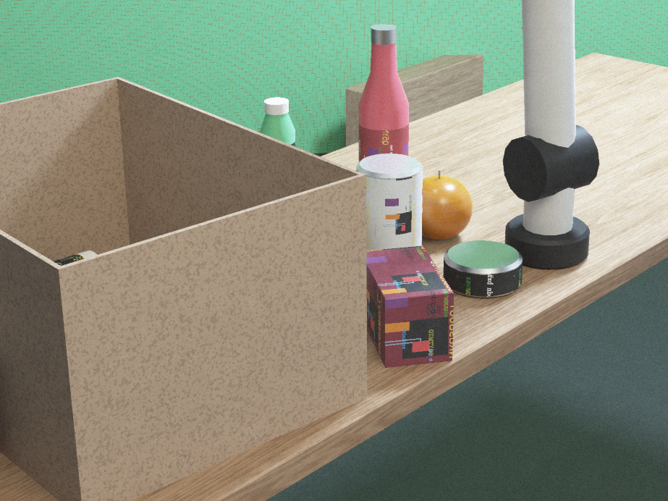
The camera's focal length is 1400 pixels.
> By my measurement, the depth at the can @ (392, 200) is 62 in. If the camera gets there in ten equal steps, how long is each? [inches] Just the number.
6.2
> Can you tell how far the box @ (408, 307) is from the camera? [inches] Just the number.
53.7
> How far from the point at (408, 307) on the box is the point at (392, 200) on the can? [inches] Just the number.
9.4
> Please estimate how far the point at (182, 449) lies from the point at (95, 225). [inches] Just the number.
17.2
